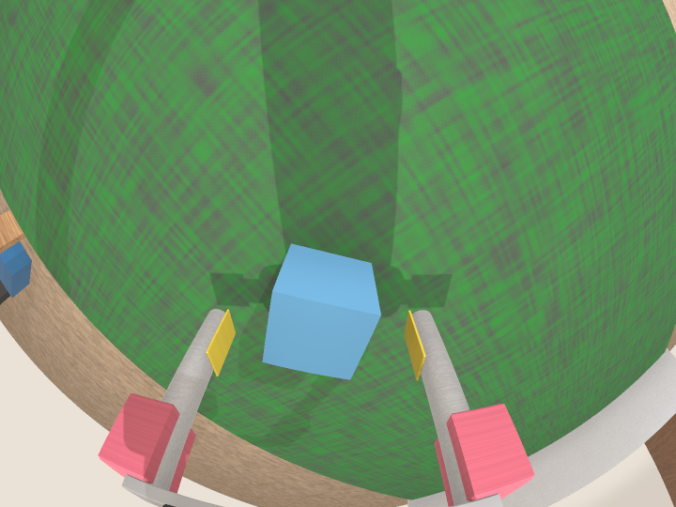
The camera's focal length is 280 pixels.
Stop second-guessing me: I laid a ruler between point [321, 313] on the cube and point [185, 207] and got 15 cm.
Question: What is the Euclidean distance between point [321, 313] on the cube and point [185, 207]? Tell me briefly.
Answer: Going straight from point [321, 313] on the cube to point [185, 207] covers 15 cm.

